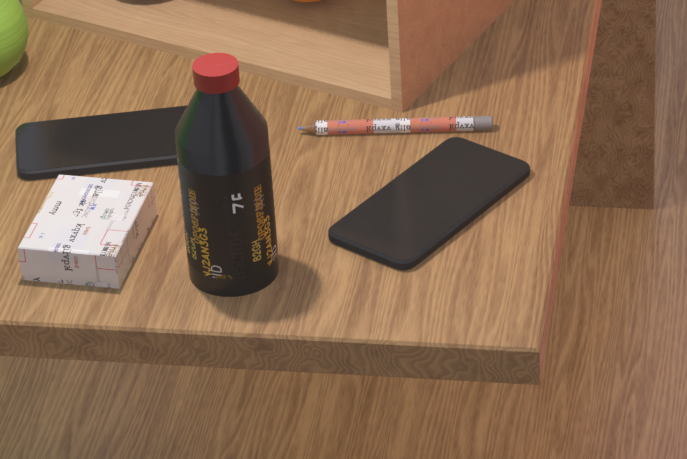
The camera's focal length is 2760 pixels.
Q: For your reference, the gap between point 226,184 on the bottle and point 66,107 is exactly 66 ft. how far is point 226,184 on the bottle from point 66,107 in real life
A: About 1 ft, going by the photo. Is 66 ft a typo?
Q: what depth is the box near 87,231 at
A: 6 ft
